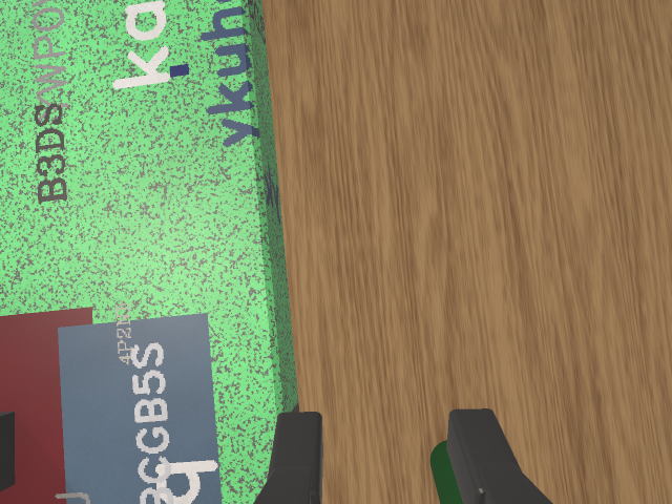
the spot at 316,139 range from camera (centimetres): 111
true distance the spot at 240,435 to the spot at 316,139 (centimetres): 100
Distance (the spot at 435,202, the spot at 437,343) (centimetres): 30.1
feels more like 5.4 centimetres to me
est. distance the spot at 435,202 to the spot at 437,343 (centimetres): 30.1
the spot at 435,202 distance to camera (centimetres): 107.4
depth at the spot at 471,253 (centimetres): 105.8
